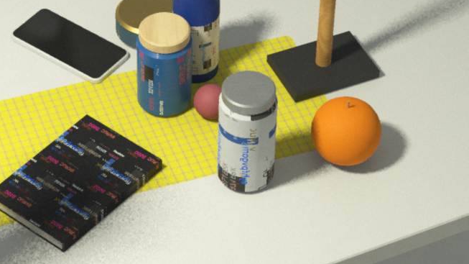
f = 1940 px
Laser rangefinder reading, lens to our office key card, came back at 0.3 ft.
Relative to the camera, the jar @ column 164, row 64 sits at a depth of 7.6 ft.
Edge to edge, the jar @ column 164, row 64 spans 0.2 ft.
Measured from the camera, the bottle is 7.8 ft away.
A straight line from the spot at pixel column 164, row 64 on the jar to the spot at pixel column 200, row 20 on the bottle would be 0.3 ft long.
